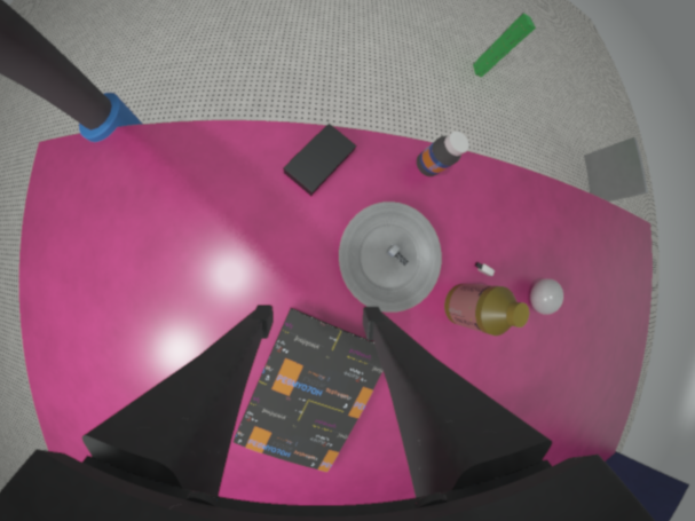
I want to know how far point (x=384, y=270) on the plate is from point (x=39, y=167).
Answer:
64.7 cm
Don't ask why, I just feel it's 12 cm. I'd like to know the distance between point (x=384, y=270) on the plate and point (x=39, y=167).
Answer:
64.7 cm
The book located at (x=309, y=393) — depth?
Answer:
35.3 cm
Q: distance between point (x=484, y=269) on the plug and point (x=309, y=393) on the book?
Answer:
32.4 cm
